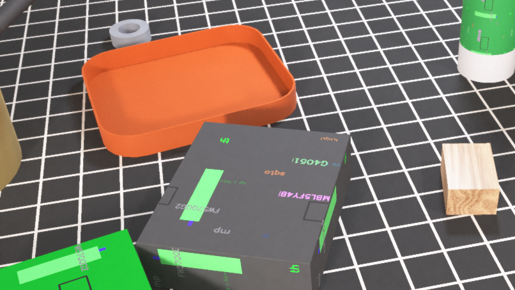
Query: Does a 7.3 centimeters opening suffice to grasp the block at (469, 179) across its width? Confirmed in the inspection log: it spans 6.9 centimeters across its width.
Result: Yes.
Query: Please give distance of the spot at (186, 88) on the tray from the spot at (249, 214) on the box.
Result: 41.5 centimeters.
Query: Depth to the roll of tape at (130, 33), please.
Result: 131.1 centimeters.
